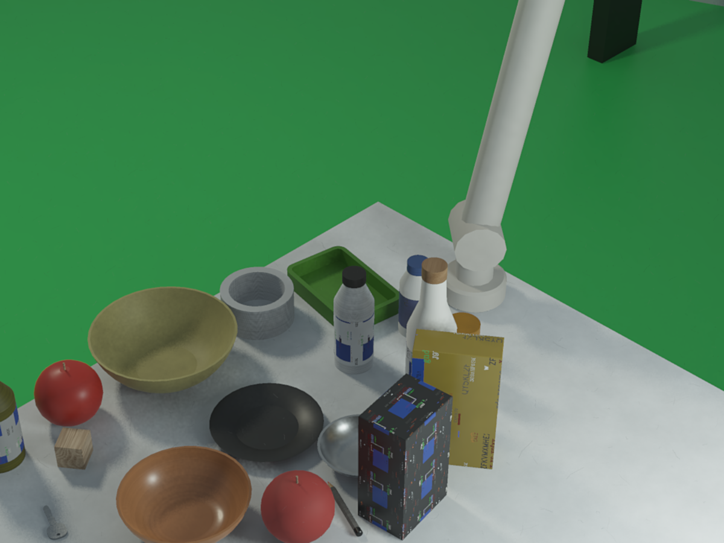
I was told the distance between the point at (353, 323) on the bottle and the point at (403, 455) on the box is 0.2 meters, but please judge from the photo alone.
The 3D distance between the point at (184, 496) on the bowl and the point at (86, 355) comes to 1.6 meters.
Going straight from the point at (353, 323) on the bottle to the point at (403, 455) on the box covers 0.3 meters.
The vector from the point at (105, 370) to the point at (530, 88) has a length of 0.6 meters.
